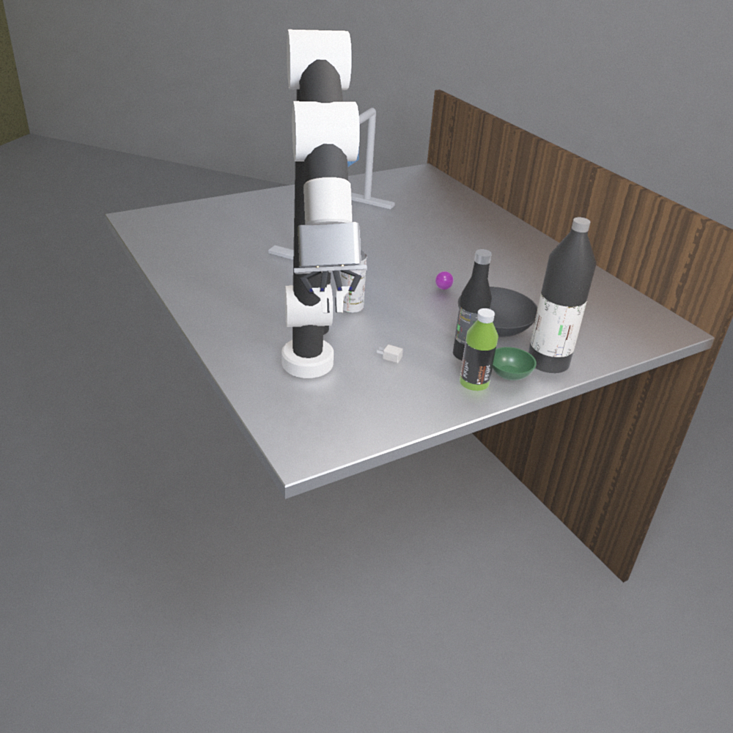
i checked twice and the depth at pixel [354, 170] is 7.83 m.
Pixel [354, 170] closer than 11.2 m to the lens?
Yes
